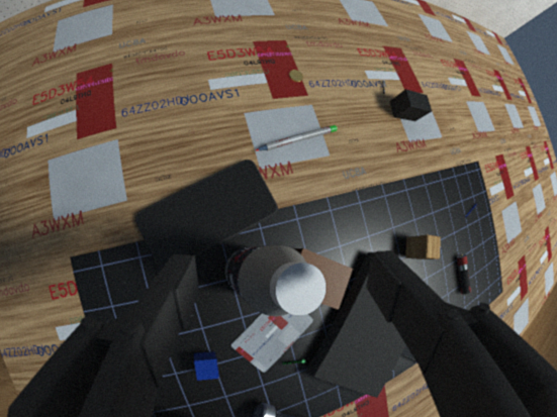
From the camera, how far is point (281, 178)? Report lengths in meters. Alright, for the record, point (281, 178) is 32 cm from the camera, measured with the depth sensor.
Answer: 0.32 m
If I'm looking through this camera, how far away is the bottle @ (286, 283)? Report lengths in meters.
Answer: 0.146 m
